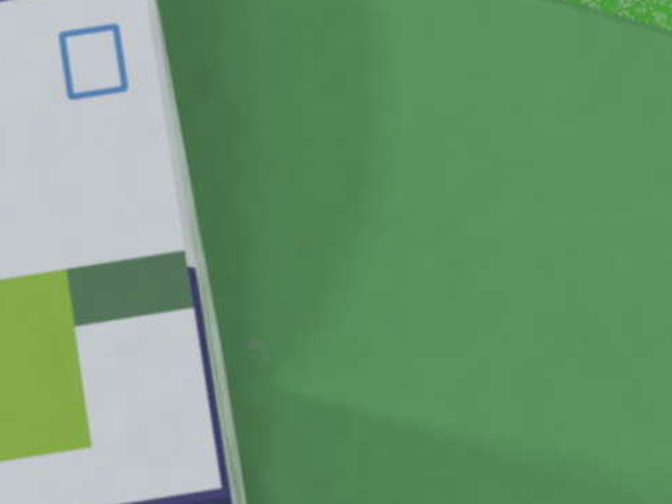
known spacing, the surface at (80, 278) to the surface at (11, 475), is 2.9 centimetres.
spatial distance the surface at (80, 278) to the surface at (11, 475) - 2.9 centimetres.
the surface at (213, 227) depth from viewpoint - 75.9 centimetres.
